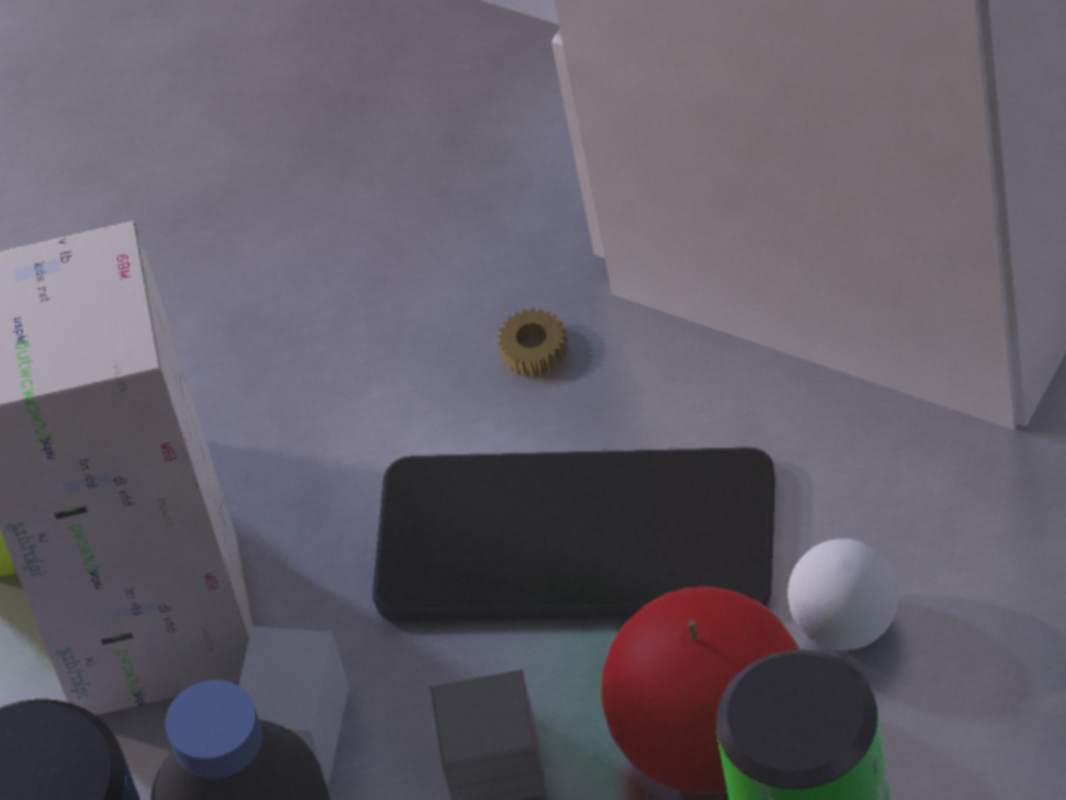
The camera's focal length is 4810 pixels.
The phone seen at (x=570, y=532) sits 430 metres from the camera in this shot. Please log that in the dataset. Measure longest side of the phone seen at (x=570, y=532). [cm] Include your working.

430 metres can't be right, so I'll go by the picture.
Depth ≈ 178.1 cm
Endpoints: (377, 539), (772, 530)
Apparent size = √((772 - 377)² + (539 - 530)²) = 395 px
Actual size = depth · apparent size / focal length = 178.1 · 395 / 4810 = 14.6 cm
